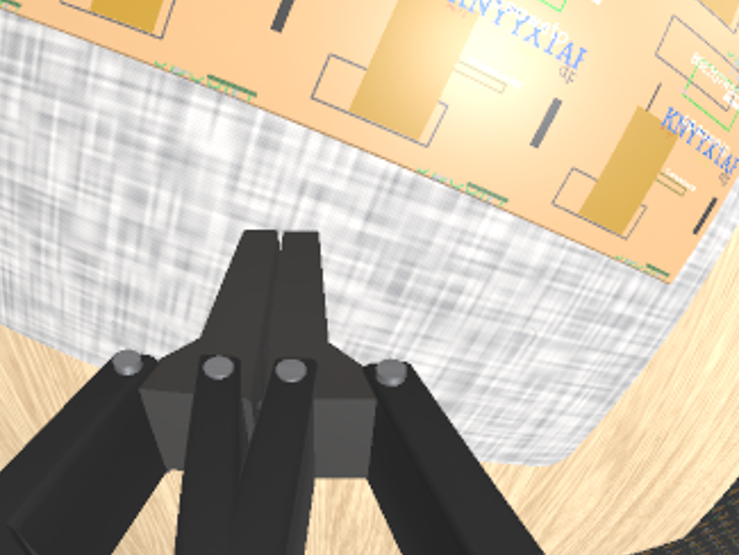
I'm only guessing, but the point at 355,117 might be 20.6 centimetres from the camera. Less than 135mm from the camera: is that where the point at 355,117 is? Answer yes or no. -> yes
